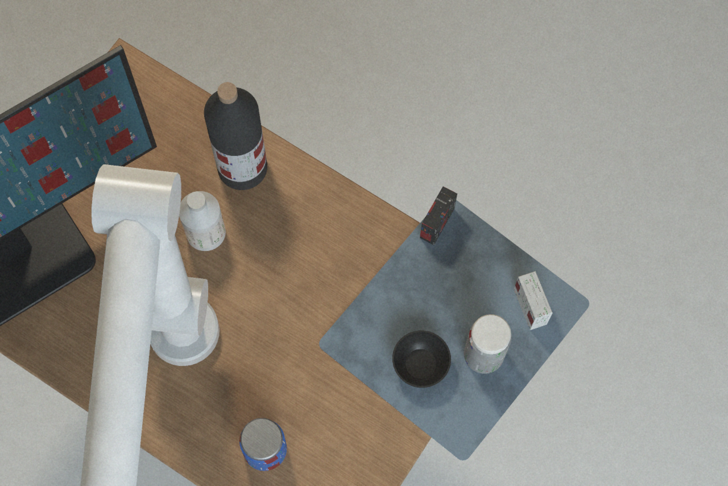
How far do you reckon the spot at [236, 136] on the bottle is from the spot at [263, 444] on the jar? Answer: roughly 1.6 ft
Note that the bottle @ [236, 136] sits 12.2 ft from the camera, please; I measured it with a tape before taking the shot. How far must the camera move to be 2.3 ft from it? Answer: 9.9 ft
